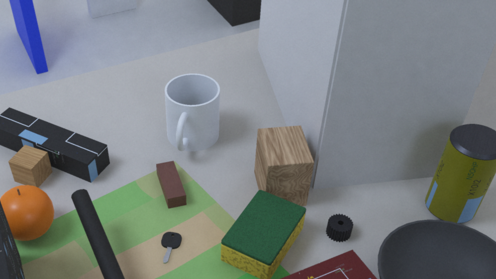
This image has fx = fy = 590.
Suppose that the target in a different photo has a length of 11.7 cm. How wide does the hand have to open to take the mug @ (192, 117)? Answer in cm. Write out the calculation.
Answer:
Distance from the camera ≈ 86.6 cm
Endpoints: (166, 112), (219, 112)
Span in the image = 219 − 166 = 53 px
Physical span = distance from the camera × span in the image ÷ focal length = 86.6 × 53 ÷ 590 = 7.8 cm
